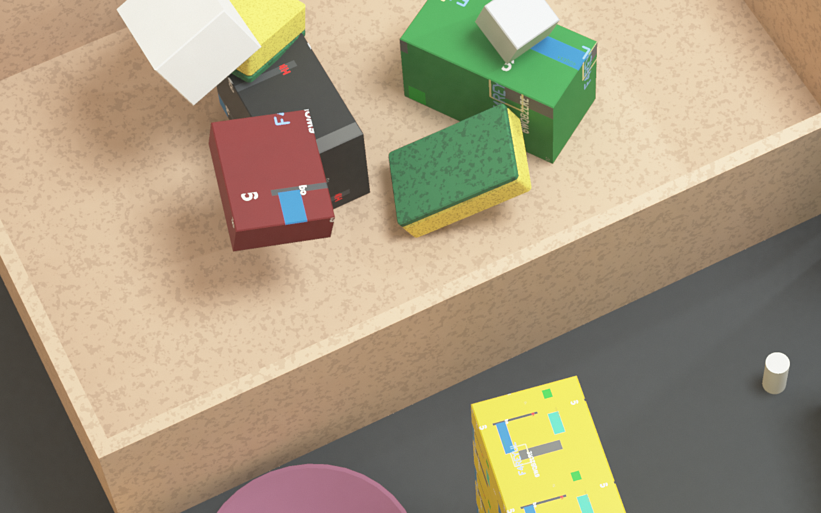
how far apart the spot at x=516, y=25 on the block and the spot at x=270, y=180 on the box 21 centimetres.
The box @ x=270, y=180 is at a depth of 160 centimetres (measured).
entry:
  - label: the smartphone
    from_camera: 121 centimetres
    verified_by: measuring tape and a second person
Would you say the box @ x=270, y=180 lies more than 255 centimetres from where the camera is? No.
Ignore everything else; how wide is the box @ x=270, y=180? 7 centimetres.
